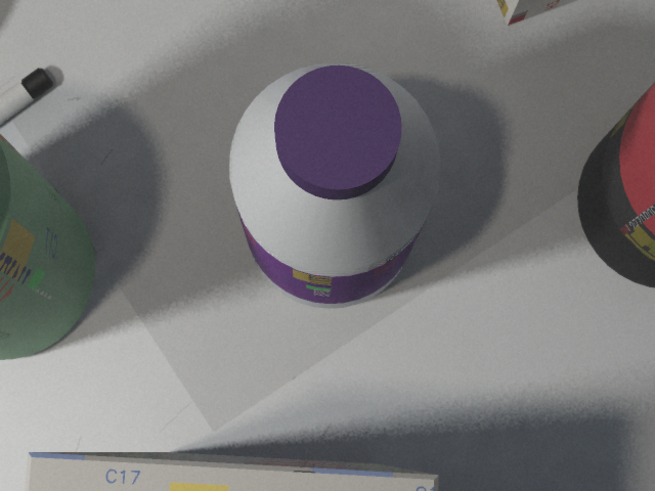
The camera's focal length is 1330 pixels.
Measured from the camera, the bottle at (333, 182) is 311 mm away.
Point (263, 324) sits 443 mm from the camera.
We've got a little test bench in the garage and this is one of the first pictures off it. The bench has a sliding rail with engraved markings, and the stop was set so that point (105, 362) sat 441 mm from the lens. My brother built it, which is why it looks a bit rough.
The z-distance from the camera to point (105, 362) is 441 mm.
